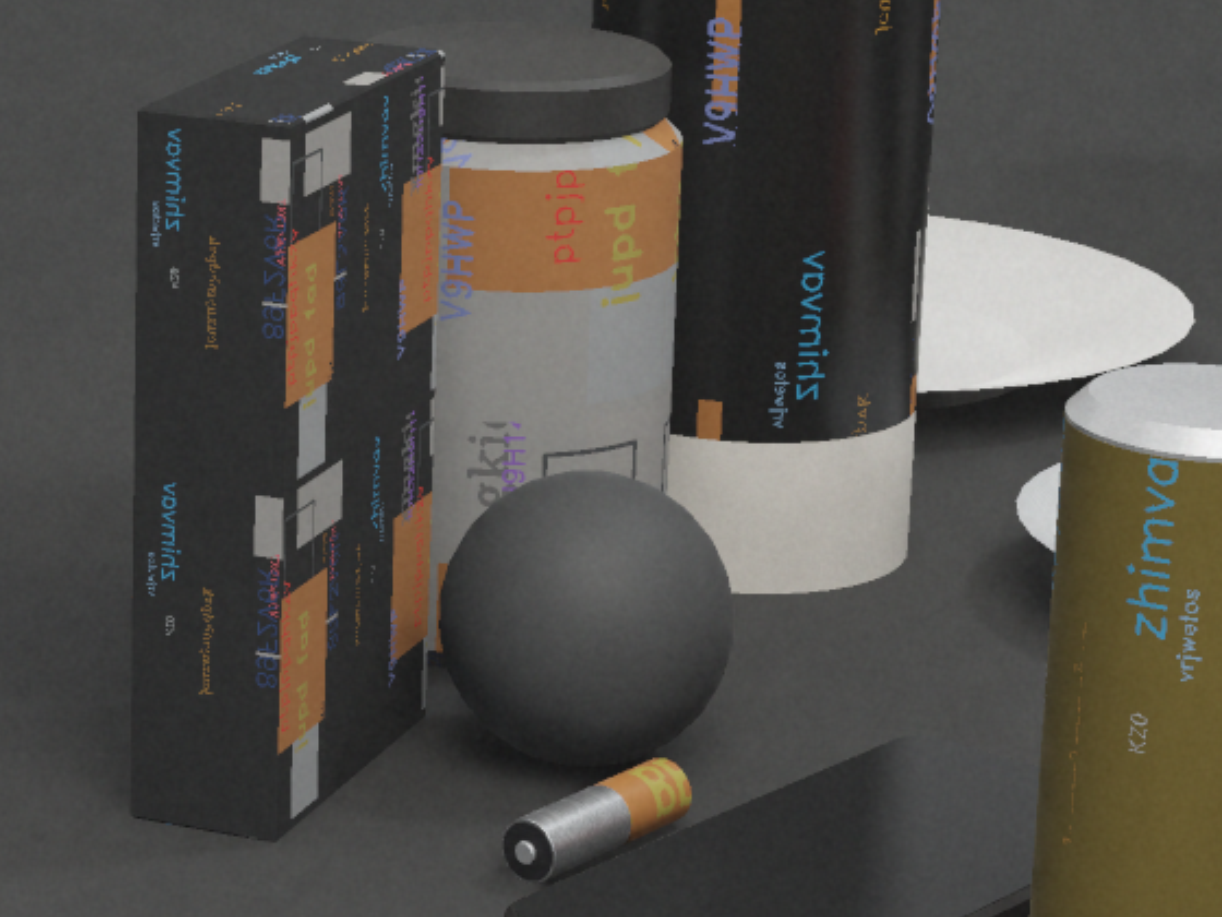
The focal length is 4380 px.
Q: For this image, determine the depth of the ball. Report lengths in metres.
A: Its depth is about 0.957 metres.
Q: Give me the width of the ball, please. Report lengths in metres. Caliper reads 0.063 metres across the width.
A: 0.063 metres
